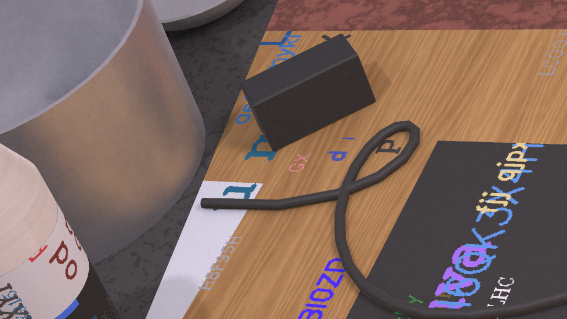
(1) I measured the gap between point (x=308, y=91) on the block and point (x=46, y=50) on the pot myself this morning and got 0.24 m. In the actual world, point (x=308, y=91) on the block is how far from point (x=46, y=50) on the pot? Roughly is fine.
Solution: 0.24 m
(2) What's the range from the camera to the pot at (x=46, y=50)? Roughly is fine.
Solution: About 1.25 m
